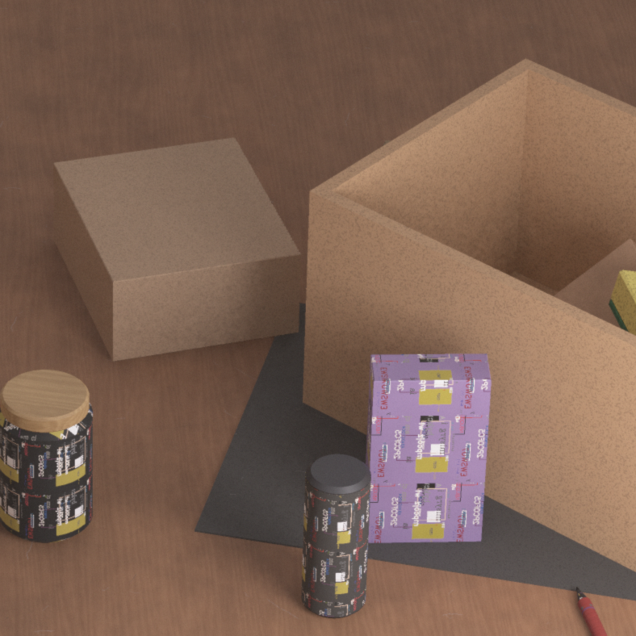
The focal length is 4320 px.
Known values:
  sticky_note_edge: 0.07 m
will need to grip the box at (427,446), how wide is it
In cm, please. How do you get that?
Distance: about 357.4 cm
Endpoints: (366, 445), (485, 450)
Span in pixels = sqrt((485 - 366)^2 + (450 - 445)^2) = 119 px
True span = distance * span in pixels / focal length = 357.4 * 119 / 4320 = 9.8 cm
